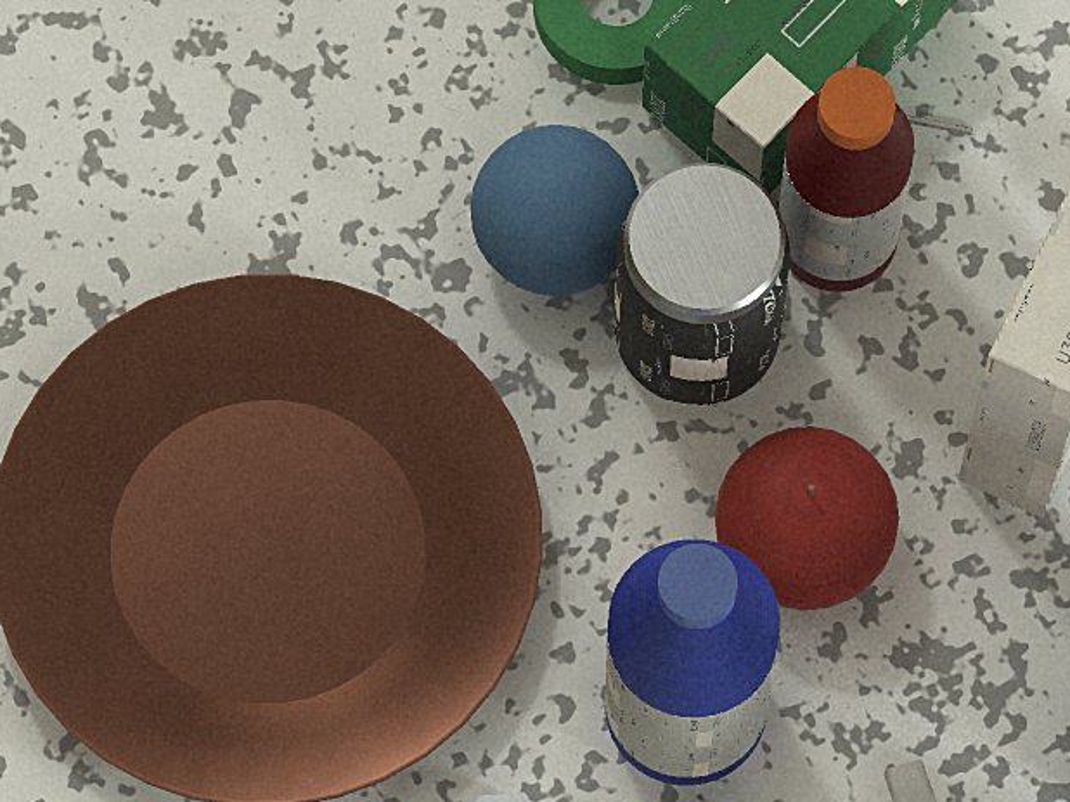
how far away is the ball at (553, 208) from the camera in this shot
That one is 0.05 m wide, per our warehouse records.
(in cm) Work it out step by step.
True span: about 5.0 cm (as stated)
Edge pixels: (473, 185), (619, 229)
Span in the image = sqrt((619 - 473)^2 + (229 - 185)^2) = 152 px
Focal length: about 5510 px
Depth = focal length * true span / span in the image = 5510 * 5.0 / 152 = 181.2 cm
